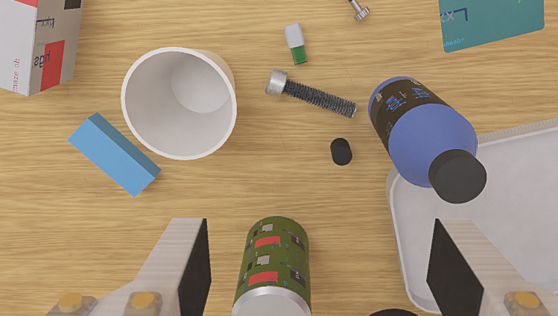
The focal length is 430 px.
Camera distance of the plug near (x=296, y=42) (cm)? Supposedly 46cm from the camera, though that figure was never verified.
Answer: 37.2cm
